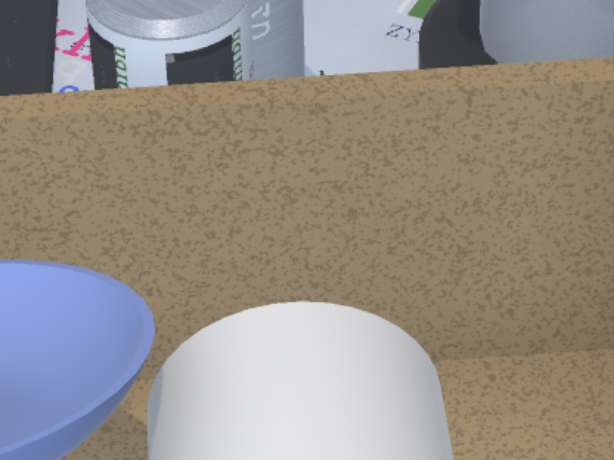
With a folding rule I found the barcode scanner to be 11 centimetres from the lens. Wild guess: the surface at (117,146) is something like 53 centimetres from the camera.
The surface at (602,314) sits 72.8 centimetres from the camera.
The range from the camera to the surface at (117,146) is 66.4 centimetres.
